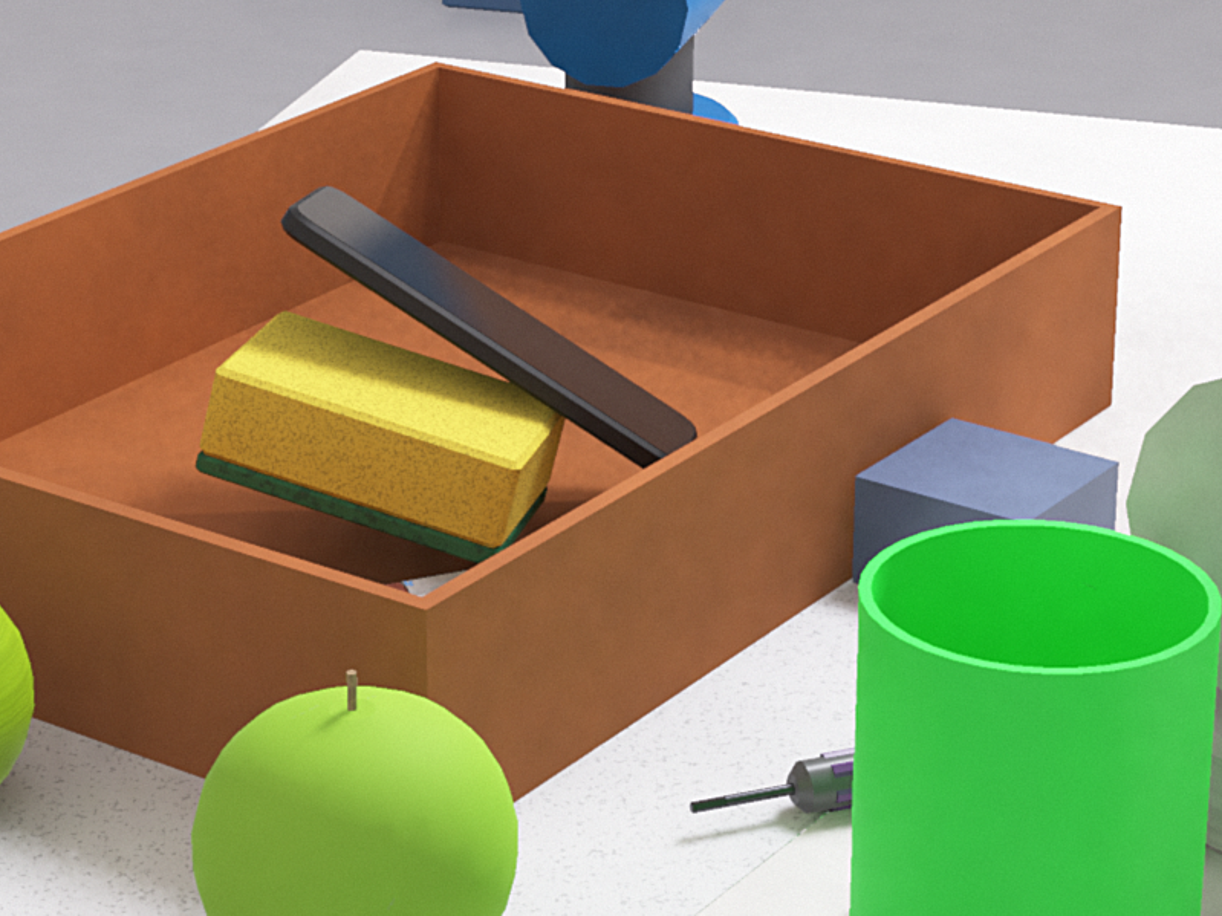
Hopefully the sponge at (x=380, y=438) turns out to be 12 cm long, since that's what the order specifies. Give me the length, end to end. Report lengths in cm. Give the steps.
Depth ≈ 115.5 cm
Edges: (214, 381), (547, 490)
Apparent size = √((547 - 214)² + (490 - 381)²) = 350 px
Focal length ≈ 3690 px
Real size = depth × apparent size / focal length = 115.5 × 350 / 3690 = 11.0 cm
